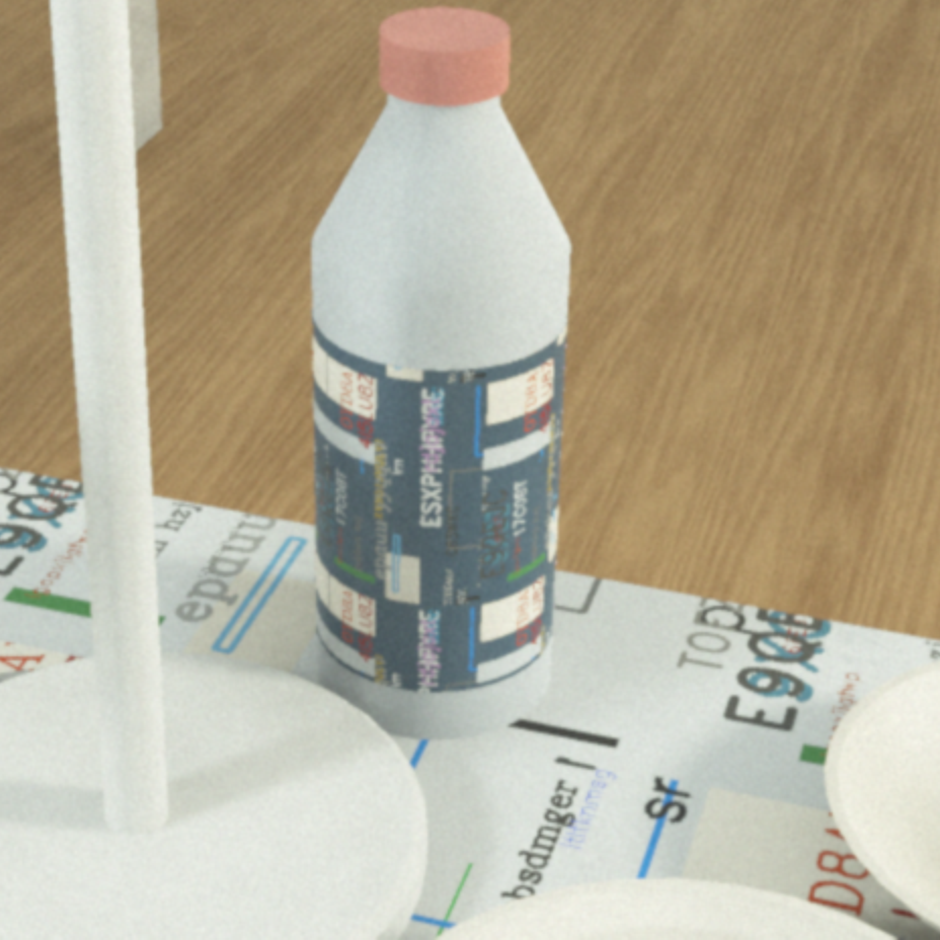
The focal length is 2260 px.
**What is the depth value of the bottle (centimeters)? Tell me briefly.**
Its depth is about 52.8 cm.

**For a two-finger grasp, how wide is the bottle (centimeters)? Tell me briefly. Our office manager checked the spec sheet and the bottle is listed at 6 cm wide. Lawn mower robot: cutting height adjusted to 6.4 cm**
6 cm wide.

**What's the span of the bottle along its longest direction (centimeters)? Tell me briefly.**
It's 18.4 cm long.

